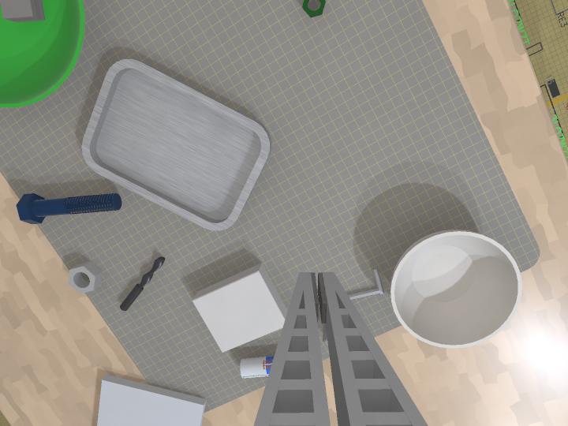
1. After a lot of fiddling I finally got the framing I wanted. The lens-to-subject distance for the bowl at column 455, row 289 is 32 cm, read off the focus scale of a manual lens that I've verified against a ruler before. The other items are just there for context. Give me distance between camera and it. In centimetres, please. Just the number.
32
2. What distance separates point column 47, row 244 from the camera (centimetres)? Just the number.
35.1
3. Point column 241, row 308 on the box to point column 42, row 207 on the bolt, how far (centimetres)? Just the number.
17
